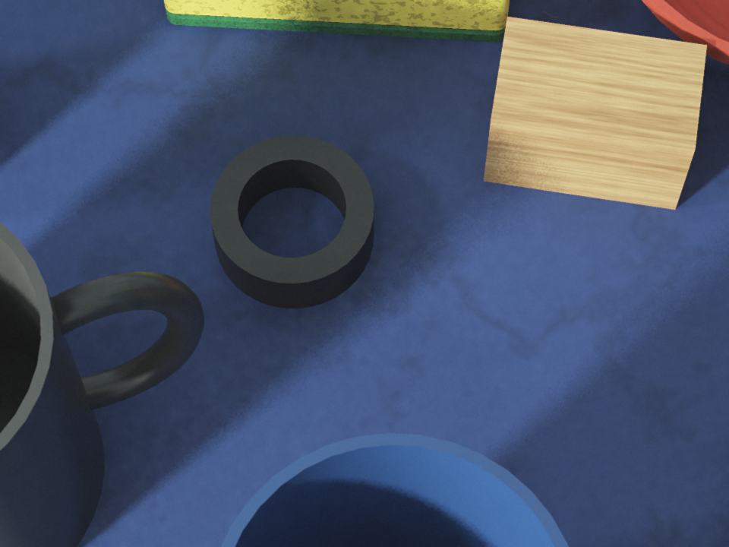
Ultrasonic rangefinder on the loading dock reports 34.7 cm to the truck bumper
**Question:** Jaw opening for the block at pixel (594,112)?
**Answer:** 5.9 cm

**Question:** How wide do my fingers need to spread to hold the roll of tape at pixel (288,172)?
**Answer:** 4.8 cm

